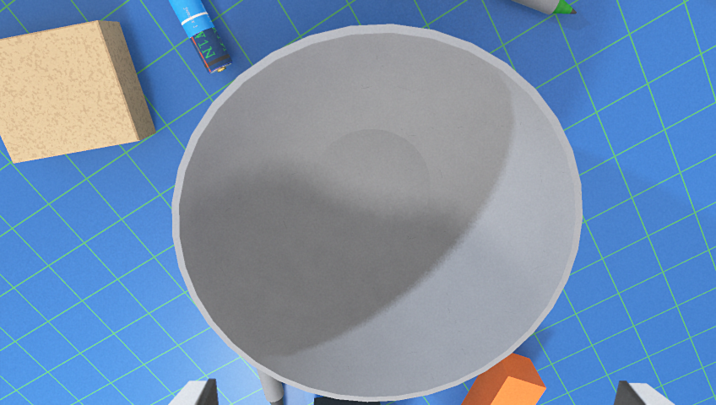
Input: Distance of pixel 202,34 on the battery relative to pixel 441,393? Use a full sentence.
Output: The 3D distance between pixel 202,34 on the battery and pixel 441,393 comes to 28.2 cm.
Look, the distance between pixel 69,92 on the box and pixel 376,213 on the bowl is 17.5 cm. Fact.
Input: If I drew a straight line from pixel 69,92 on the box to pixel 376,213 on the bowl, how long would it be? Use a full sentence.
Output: Measured point to point, pixel 69,92 on the box and pixel 376,213 on the bowl are 17.5 cm apart.
